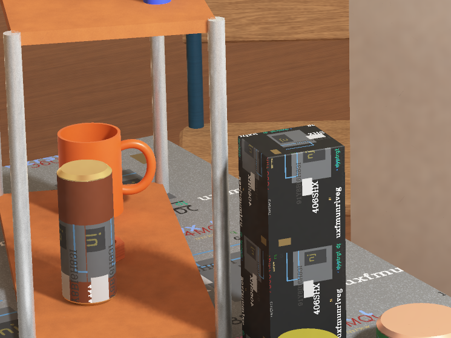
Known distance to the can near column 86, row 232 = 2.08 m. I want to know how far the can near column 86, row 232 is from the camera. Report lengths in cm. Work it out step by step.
Distance = 208.0 cm (from the question)
So the depth is 208.0 cm.
